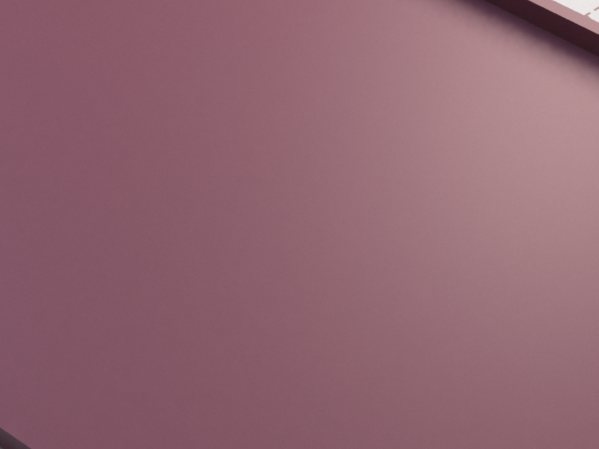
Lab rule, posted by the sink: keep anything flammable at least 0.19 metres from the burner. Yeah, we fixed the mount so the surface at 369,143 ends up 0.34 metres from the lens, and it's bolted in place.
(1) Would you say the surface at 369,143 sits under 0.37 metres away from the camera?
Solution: Yep
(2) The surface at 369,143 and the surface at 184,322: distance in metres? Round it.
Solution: Straight line: 0.06 metres.
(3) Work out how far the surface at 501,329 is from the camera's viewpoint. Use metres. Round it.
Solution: 0.31 metres from the camera.
